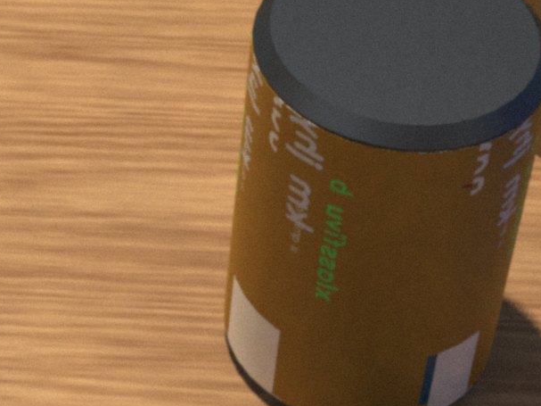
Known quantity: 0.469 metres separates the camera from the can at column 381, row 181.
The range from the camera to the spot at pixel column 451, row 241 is 0.485 metres.
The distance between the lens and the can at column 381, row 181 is 0.469 metres.
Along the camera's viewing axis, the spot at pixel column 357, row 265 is 0.488 metres out.
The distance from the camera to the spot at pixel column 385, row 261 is 0.486 metres.
